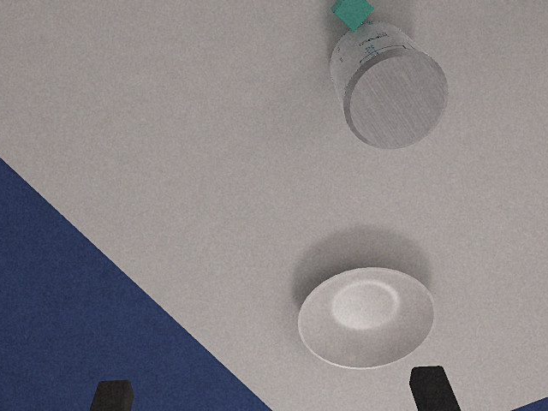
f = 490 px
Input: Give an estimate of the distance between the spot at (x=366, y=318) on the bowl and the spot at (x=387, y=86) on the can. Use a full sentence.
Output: A string stretched from the spot at (x=366, y=318) on the bowl to the spot at (x=387, y=86) on the can would measure 34 cm.
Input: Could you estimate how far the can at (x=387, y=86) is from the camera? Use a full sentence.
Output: The distance from the camera to the can at (x=387, y=86) is 34 cm.
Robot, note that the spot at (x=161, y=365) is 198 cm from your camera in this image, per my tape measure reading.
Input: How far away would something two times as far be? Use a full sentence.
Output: That comes to 396 cm.
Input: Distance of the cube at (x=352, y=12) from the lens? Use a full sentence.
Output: Seen from the camera, the cube at (x=352, y=12) lies at a depth of 43 cm.
